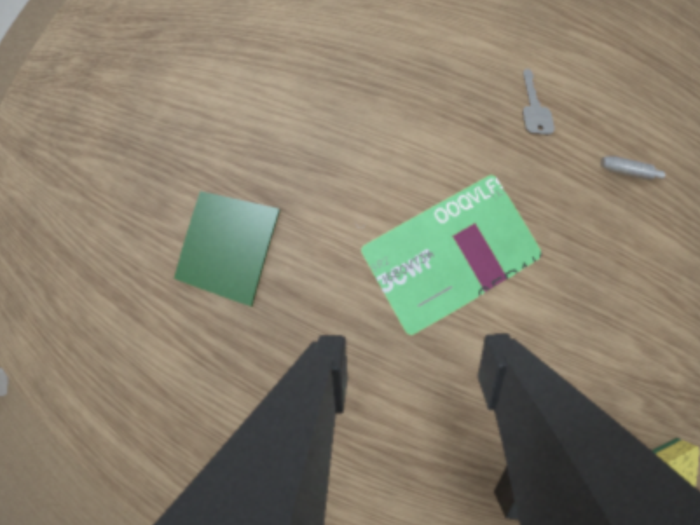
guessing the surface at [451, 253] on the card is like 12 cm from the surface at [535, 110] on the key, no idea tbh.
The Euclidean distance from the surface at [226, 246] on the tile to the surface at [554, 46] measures 25.6 cm.
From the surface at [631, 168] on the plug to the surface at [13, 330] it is 51.7 cm.
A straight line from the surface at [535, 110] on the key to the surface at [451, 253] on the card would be 10.5 cm long.
